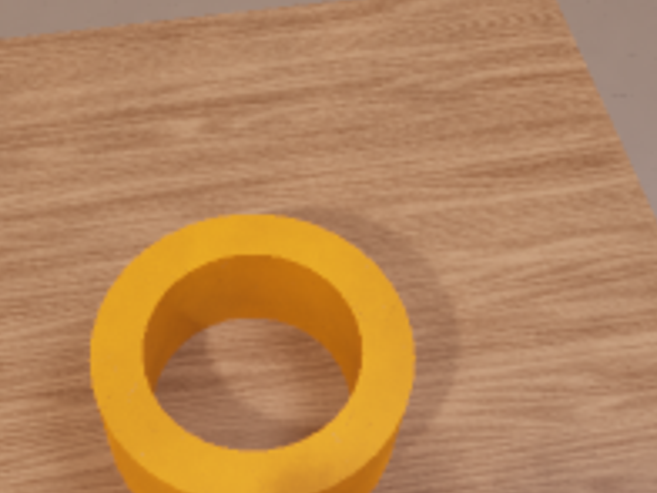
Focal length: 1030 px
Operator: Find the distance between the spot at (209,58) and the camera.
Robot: approximately 49.1 centimetres
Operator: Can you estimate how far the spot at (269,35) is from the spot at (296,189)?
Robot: approximately 9.3 centimetres
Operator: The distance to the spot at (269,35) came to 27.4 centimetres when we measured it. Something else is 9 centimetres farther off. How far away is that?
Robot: 36.4 centimetres
